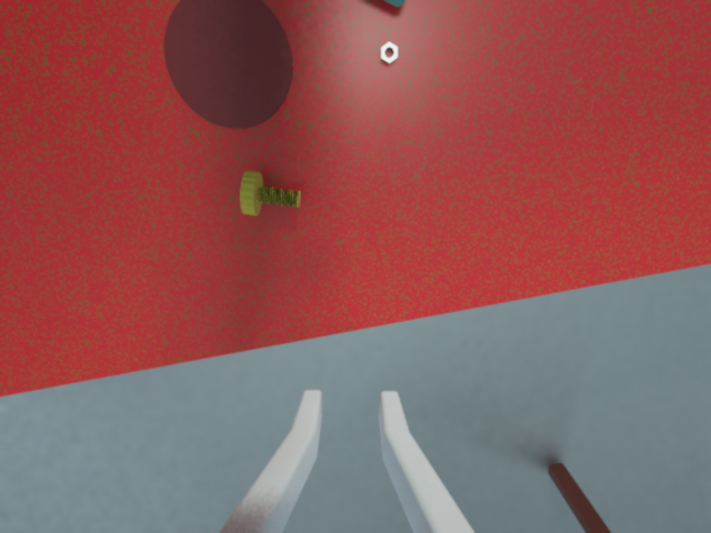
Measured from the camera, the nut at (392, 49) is 0.275m away.
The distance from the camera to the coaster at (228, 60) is 0.273m.
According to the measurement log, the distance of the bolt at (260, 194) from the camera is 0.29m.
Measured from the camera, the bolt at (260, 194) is 0.29m away.
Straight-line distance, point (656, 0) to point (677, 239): 0.226m.
